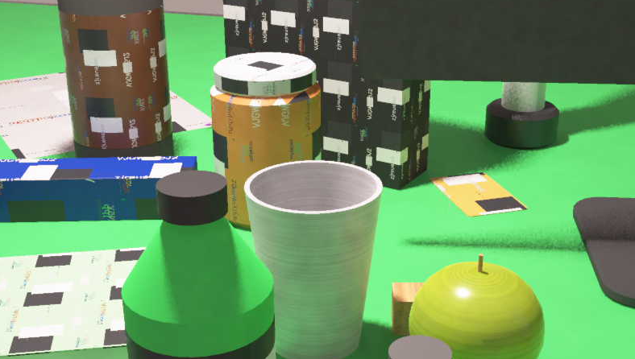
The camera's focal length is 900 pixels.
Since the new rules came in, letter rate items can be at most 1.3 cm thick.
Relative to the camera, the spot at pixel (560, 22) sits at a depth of 60.8 cm.
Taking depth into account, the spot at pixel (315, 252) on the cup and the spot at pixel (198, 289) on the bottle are 13.7 cm apart.
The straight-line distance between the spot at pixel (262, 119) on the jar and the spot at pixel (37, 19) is 90.7 cm.
